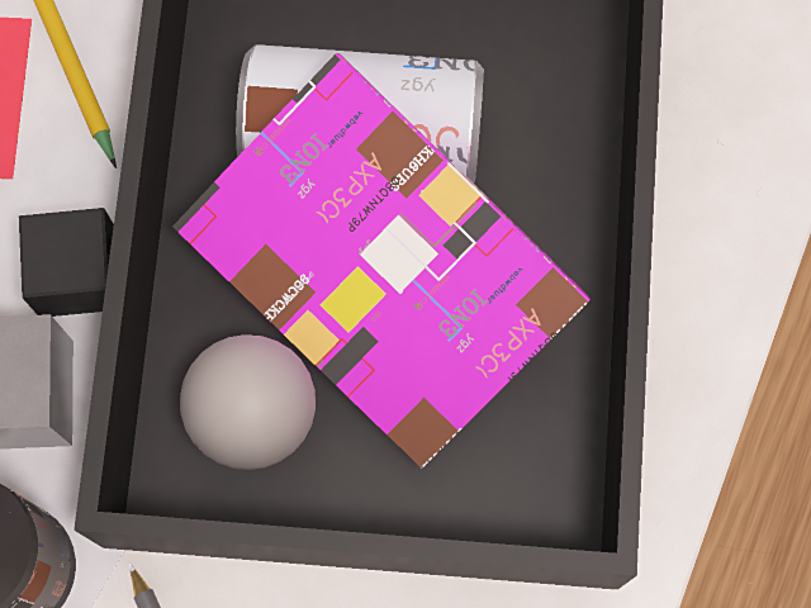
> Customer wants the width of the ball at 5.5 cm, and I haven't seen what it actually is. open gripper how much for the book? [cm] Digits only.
11.9
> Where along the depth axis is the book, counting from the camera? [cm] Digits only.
82.3
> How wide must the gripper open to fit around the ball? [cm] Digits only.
6.5
